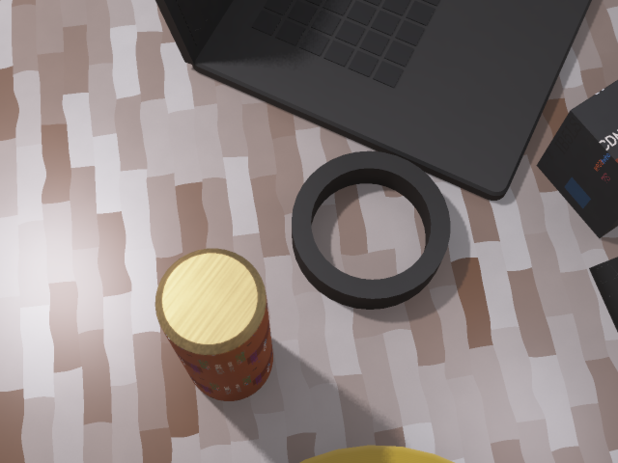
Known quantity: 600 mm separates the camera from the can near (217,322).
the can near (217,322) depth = 600 mm
